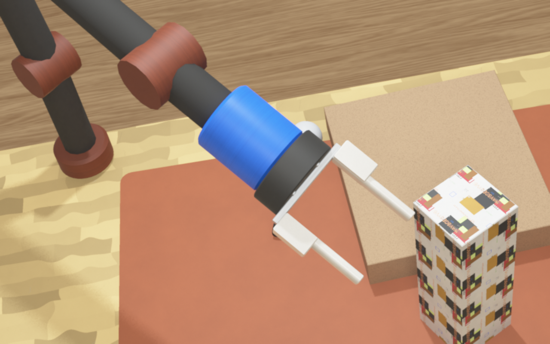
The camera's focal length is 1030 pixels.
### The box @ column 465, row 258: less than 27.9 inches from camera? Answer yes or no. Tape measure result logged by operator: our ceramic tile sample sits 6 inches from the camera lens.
No.

